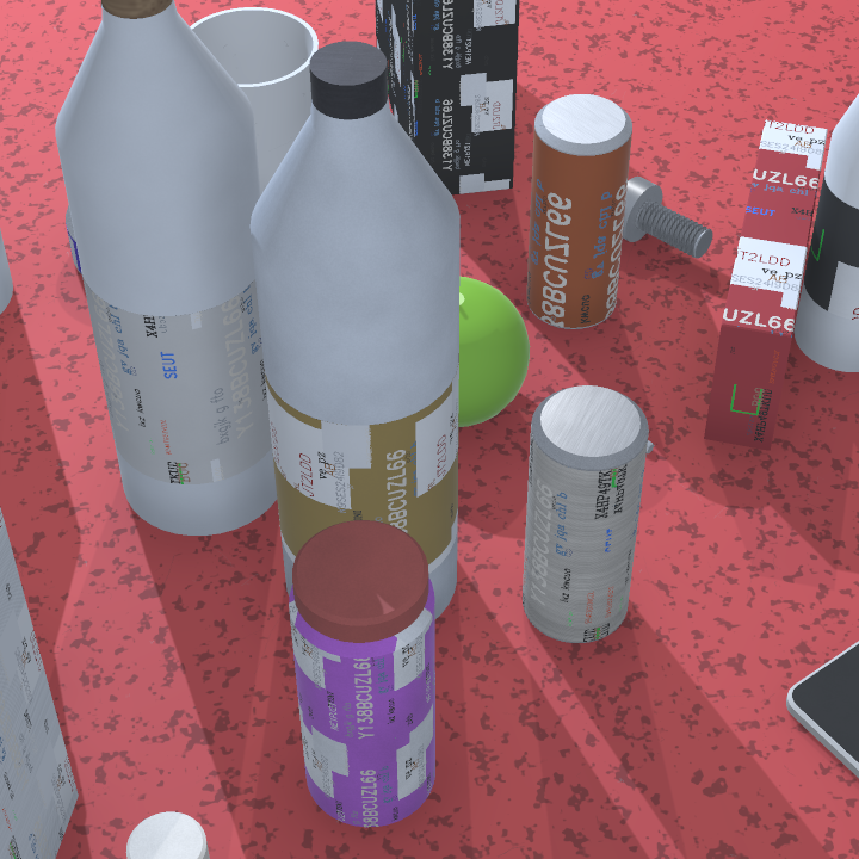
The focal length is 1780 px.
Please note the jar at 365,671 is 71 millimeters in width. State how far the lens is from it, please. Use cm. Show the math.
True size = 7.1 cm (your figure)
Edge pixels: (296, 676), (435, 670)
Apparent size = sqrt((435 - 296)**2 + (676 - 670)**2) = 139 px
Distance from the camera = focal length * true size / apparent size = 1780 * 7.1 / 139 = 90.9 cm
